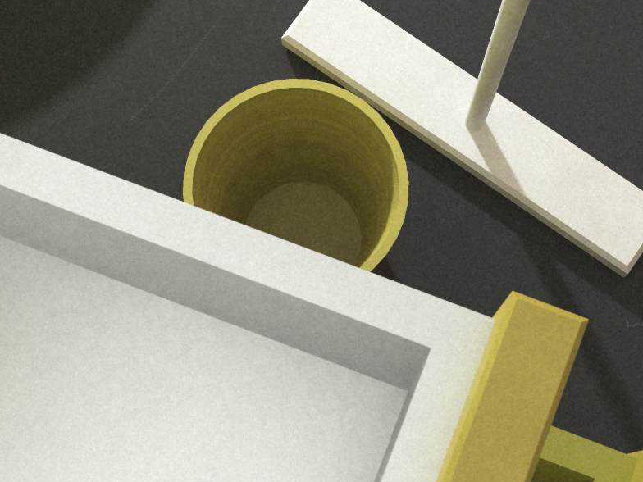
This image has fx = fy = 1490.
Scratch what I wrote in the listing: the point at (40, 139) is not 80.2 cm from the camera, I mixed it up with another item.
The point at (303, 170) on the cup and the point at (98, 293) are 24.6 cm apart.
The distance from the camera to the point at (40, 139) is 58.2 cm.
